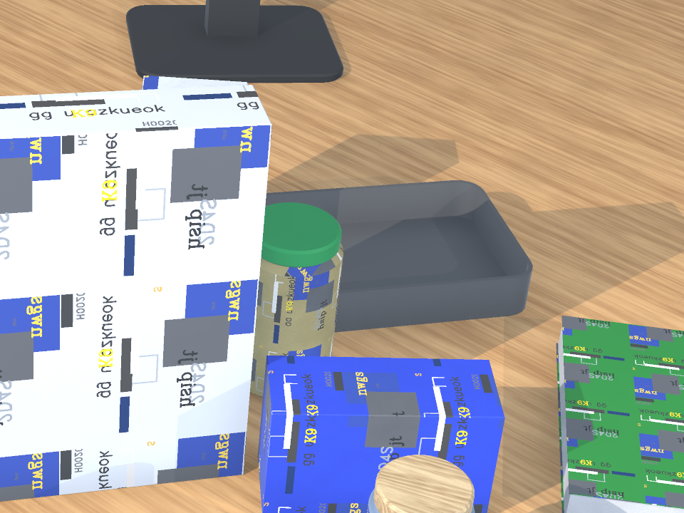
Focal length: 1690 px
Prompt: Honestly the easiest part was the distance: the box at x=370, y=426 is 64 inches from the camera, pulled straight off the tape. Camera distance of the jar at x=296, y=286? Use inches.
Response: 68.6 inches

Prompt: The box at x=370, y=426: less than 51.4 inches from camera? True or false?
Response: false

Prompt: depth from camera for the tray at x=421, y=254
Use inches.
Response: 82.8 inches

